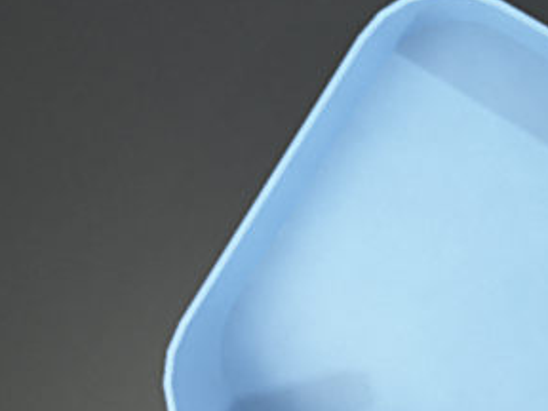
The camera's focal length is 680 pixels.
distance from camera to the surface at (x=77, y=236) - 26 centimeters
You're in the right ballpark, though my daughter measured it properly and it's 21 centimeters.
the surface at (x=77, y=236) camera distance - 21 centimeters
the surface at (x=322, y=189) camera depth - 18 centimeters
